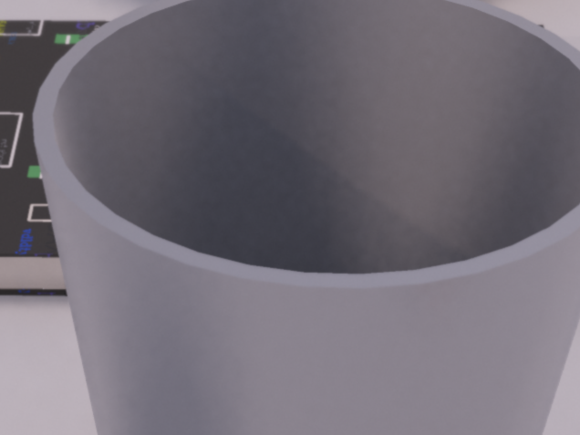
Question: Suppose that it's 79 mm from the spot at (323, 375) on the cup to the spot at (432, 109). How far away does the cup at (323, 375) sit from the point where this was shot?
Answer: ~220 mm

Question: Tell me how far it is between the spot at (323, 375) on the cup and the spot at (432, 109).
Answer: 79 mm

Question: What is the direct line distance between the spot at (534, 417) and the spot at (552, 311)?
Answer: ~25 mm

